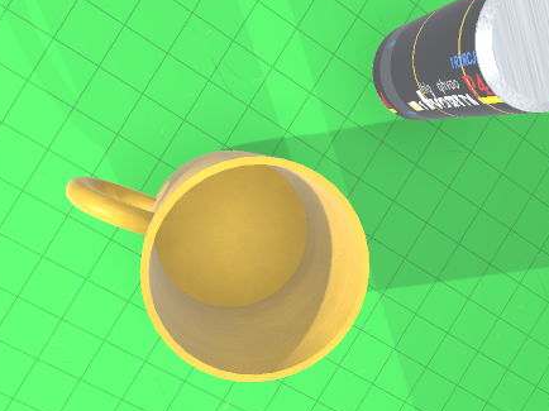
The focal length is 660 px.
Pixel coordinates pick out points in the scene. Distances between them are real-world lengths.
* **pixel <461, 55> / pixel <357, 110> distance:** 11.8 centimetres
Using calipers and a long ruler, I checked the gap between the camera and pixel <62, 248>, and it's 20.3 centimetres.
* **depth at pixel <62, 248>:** 20.3 centimetres
